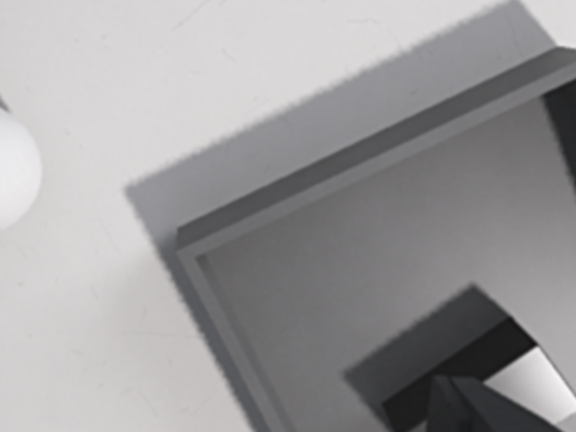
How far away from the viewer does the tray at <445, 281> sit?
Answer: 15.8 in.
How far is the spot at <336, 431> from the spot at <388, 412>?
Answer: 1.2 in.
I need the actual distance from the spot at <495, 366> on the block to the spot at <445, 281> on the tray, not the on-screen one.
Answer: 1.8 in.
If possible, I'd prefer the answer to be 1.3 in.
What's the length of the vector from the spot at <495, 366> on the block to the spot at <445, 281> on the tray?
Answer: 1.8 in.
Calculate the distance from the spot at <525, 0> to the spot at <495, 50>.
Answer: 0.9 in.
